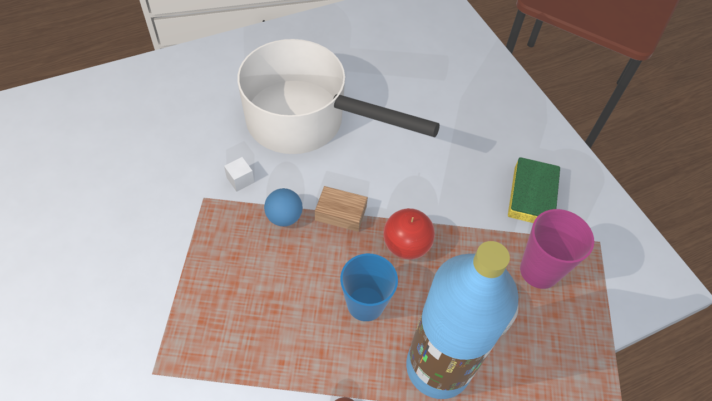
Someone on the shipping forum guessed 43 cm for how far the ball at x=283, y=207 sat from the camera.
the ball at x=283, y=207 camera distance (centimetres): 87.3
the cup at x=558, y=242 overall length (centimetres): 11.6
